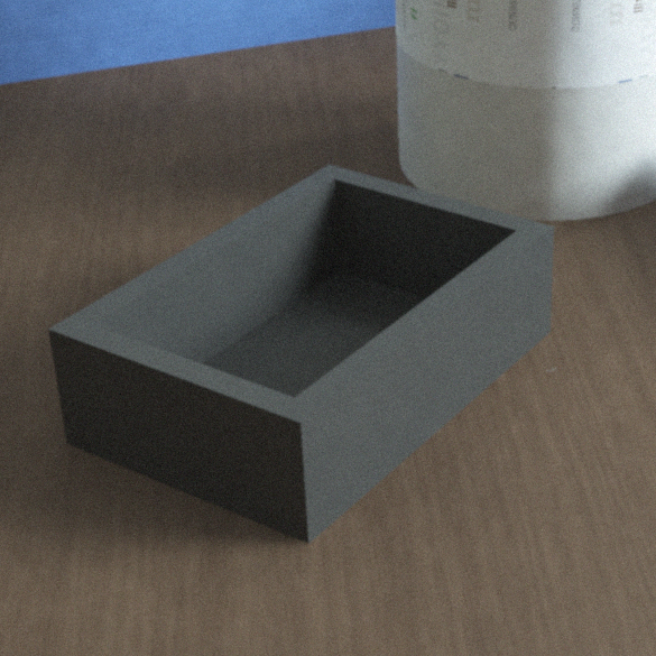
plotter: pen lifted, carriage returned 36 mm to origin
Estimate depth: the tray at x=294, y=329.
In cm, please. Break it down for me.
Actual size ≈ 11.3 cm
Edge pixels: (125, 467), (541, 223)
Size in pixels = √((541 - 125)² + (467 - 223)²) = 482 px
Focal length ≈ 1540 px
Distance = focal length · actual size / size in pixels = 1540 · 11.3 / 482 = 36.1 cm
